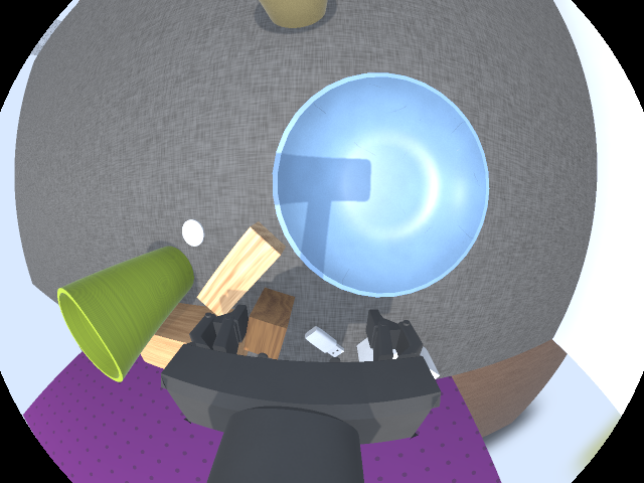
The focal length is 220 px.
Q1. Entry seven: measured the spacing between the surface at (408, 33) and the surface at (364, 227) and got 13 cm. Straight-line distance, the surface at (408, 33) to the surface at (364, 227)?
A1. 13 cm

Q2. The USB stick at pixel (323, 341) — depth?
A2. About 13.4 cm

